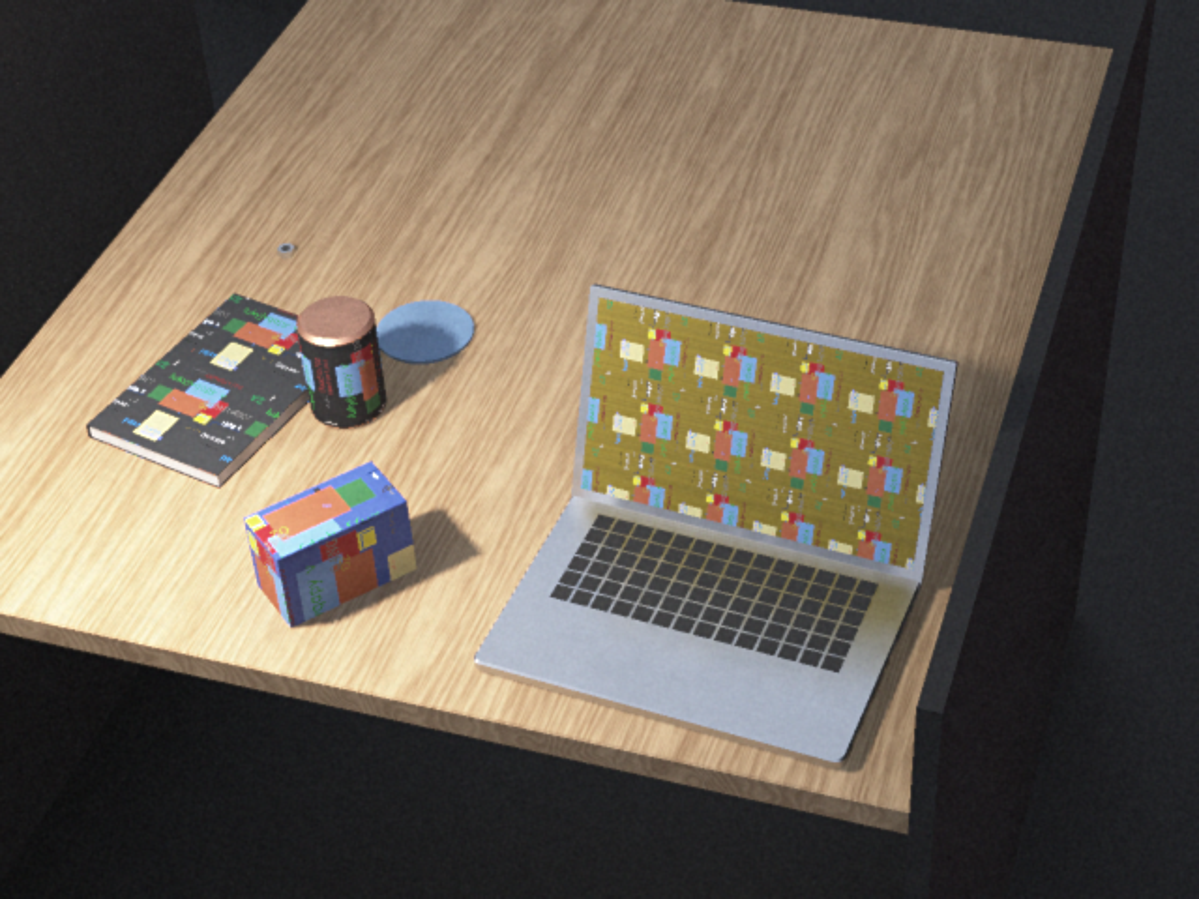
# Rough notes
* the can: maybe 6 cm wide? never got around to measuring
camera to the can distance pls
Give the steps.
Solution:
Physical span ≈ 7.2 cm
Endpoints: (303, 368), (379, 356)
Span in the image = sqrt((379 - 303)^2 + (368 - 356)^2) = 77 px
Focal length ≈ 2240 px
Distance = focal length * physical span / span in the image = 2240 * 7.2 / 77 = 209.5 cm
